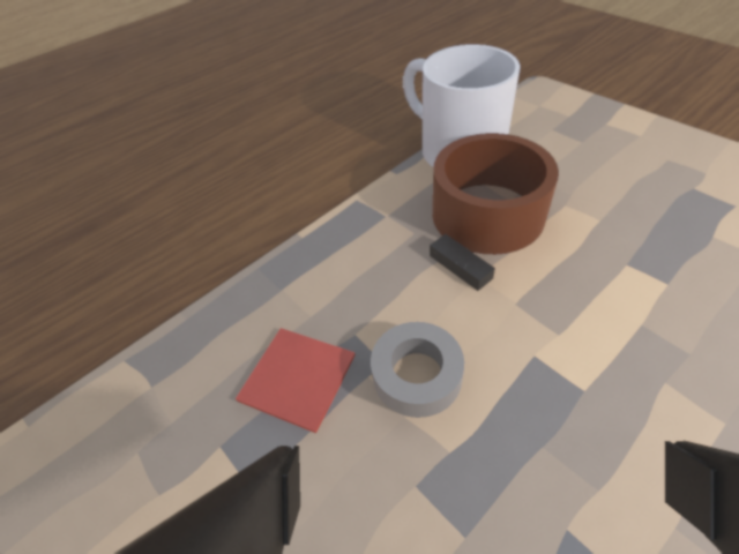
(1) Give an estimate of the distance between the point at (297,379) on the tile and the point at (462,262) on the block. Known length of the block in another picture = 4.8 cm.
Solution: 14.5 cm
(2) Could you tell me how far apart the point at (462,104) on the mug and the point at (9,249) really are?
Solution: 41.4 cm
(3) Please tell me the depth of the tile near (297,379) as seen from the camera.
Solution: 30.3 cm
